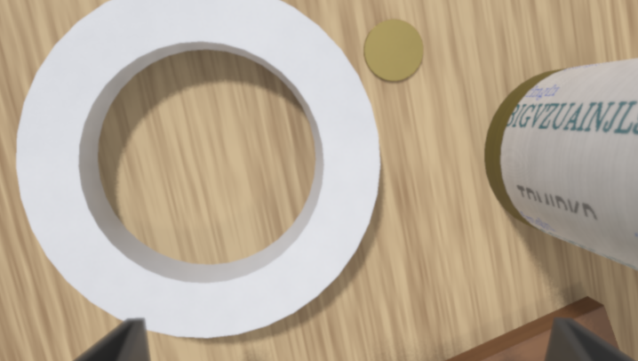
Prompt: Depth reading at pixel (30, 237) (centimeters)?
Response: ~20.8 cm.

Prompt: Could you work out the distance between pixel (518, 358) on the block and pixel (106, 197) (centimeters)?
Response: ~16 cm.

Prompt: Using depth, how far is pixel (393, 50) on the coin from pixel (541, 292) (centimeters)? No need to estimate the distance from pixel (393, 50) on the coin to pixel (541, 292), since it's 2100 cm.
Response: 2100 cm can't be right. It looks like about 10.9 cm.

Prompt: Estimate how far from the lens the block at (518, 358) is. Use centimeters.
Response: ~22.2 cm.

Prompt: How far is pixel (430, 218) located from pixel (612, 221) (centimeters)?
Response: ~8.1 cm.

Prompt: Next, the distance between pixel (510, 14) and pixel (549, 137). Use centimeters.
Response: ~6.3 cm.

